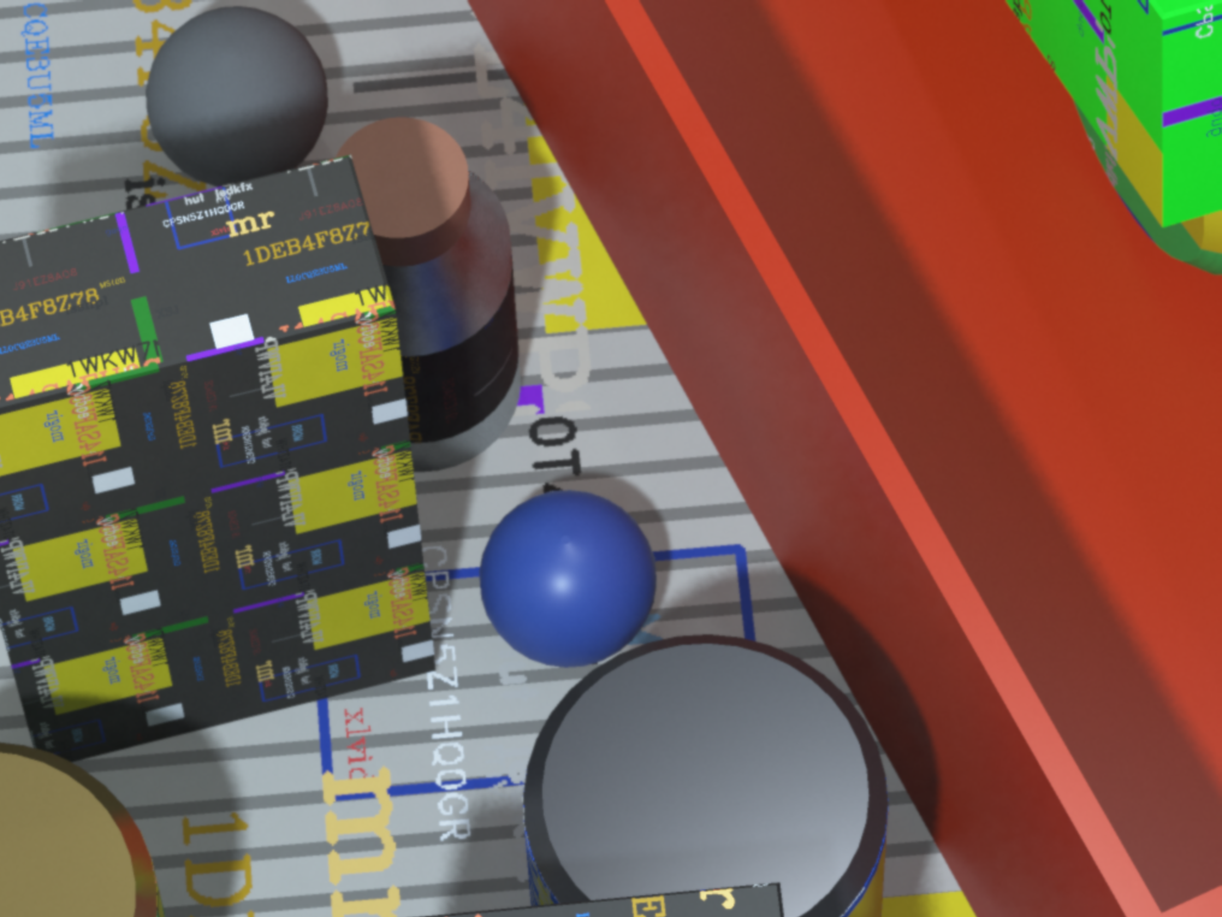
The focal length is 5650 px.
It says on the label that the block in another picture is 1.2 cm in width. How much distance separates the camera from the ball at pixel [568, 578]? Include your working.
Actual span ≈ 3.9 cm
Opposite edges: (480, 586), (654, 570)
Span in pixels = √((654 − 480)² + (586 − 570)²) = 175 px
Depth = focal length × actual span / span in pixels = 5650 × 3.9 / 175 = 125.9 cm
